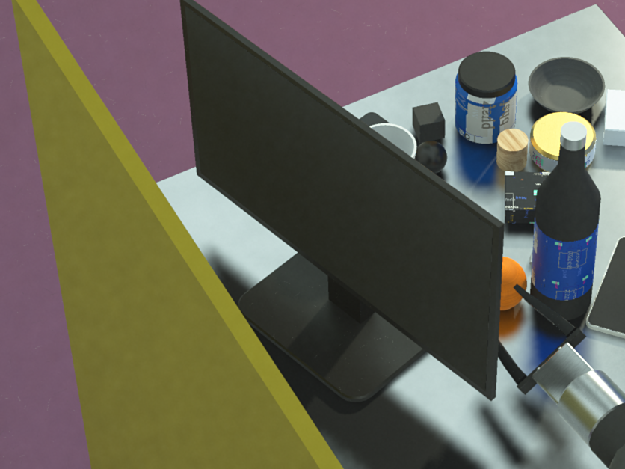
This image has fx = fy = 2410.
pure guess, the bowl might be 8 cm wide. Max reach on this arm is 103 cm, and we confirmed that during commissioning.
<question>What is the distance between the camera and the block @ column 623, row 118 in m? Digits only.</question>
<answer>3.12</answer>
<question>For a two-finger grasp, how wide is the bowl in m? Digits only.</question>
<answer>0.1</answer>
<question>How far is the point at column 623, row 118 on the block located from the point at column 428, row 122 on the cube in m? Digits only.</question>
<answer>0.25</answer>
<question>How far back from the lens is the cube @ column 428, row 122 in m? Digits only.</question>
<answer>3.12</answer>
